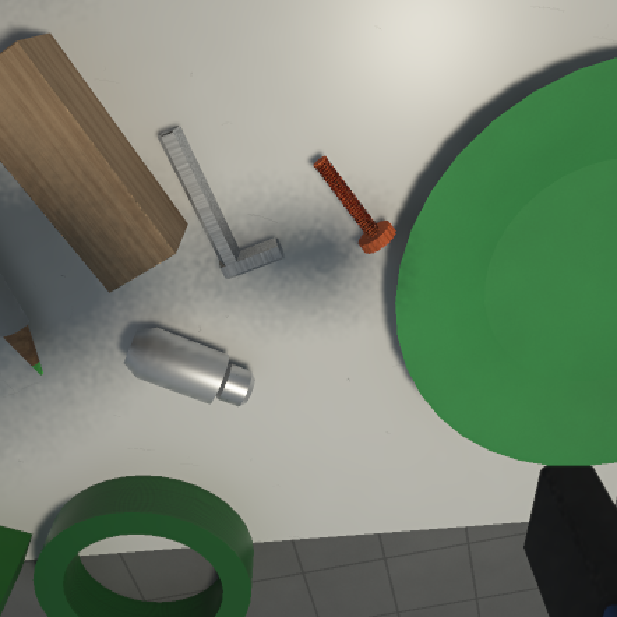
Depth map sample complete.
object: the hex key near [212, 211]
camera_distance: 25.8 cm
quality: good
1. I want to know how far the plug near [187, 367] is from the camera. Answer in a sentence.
That's 27.5 cm.
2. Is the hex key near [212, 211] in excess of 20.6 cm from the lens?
Yep.
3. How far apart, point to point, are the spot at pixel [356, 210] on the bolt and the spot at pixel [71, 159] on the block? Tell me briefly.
10.6 cm
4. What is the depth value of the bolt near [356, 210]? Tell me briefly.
25.7 cm from the camera.
